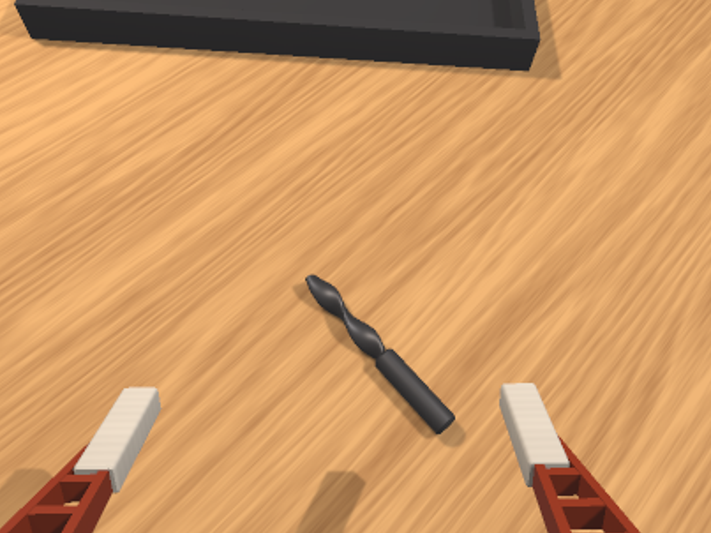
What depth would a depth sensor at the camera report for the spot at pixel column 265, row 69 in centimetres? Around 29.9 centimetres
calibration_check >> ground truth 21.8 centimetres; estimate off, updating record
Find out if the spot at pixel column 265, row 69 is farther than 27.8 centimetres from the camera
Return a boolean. False
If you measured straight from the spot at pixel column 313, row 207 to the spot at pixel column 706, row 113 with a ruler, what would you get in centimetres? Around 14.4 centimetres
